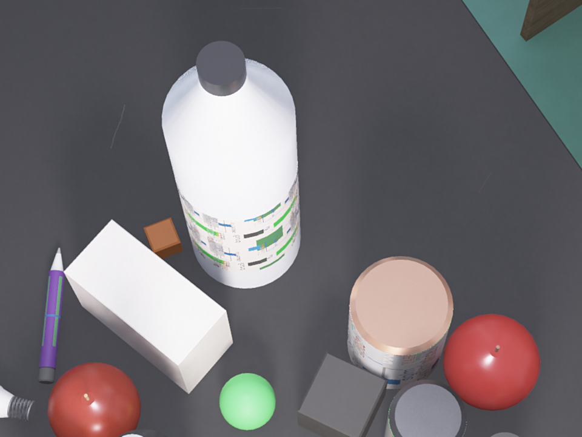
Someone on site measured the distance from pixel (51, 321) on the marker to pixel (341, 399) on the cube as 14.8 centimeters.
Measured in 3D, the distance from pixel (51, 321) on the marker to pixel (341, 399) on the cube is 14.8 centimeters.
